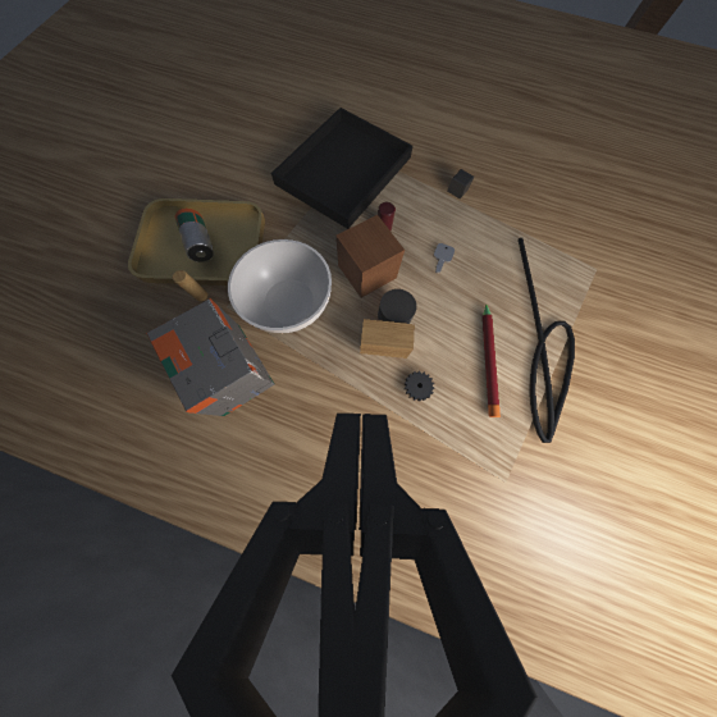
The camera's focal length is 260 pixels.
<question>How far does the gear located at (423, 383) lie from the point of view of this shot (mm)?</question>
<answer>312 mm</answer>
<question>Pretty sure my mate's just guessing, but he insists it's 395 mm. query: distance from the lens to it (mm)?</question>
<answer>312 mm</answer>
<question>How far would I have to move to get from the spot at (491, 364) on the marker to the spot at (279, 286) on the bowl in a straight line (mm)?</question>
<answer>290 mm</answer>
